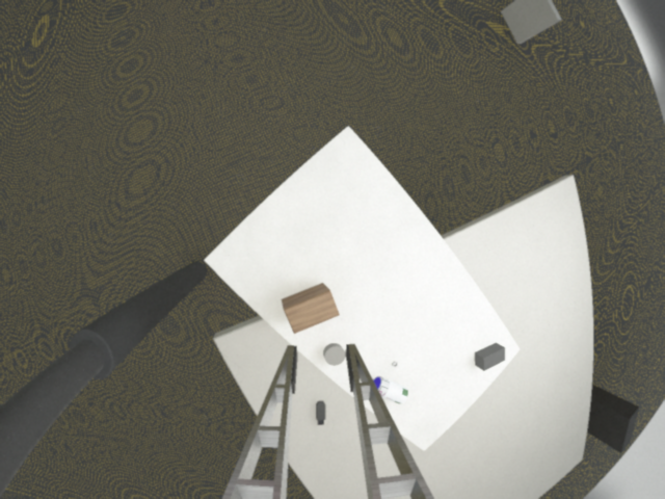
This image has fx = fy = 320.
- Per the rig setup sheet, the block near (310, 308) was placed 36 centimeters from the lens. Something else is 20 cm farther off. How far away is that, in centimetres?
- 56 cm
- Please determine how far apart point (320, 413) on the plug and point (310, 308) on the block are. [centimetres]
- 18.2 cm
